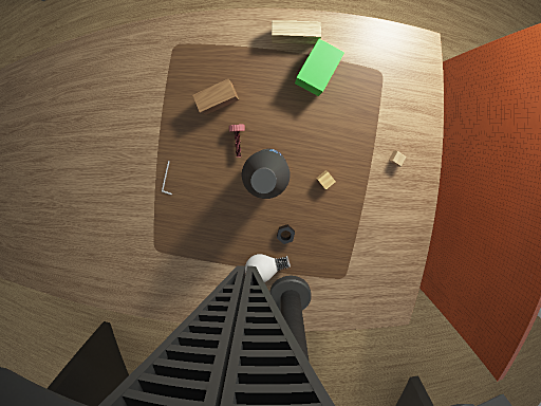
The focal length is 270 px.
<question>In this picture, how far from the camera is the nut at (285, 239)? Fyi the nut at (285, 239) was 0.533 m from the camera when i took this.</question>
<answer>0.533 m</answer>
